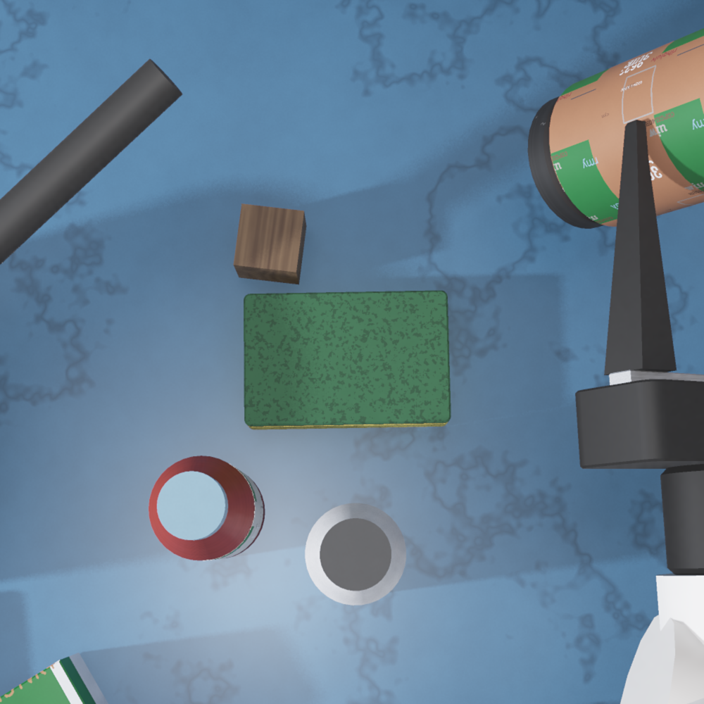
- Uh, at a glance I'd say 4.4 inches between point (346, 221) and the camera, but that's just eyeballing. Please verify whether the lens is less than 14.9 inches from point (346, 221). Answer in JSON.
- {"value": false}
